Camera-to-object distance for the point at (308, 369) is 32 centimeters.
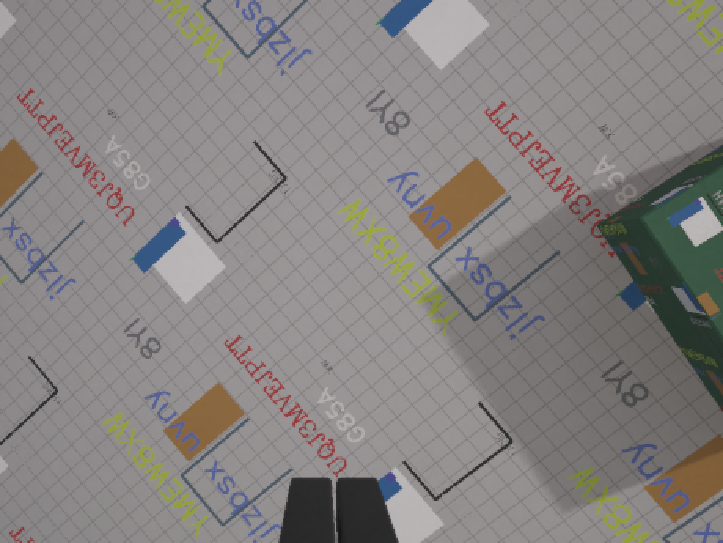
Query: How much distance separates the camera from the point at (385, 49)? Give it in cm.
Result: 31.3
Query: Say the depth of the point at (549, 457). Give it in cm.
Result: 31.1
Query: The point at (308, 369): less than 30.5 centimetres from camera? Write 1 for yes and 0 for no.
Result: 0
